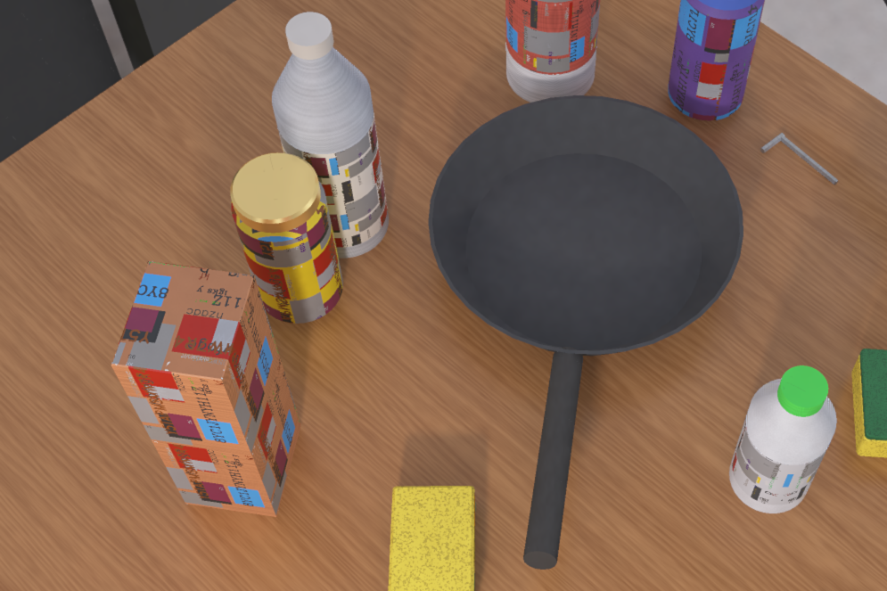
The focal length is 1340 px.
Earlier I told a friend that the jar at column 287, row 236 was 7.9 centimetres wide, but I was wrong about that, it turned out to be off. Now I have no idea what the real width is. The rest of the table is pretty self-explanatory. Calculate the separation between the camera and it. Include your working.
Real span ~ 6.3 cm
Endpoints: (242, 249), (330, 227)
Apparent span = sqrt((330 - 242)**2 + (249 - 227)**2) = 91 px
Distance from the camera = focal length * real span / apparent span = 1340 * 6.3 / 91 = 92.8 cm
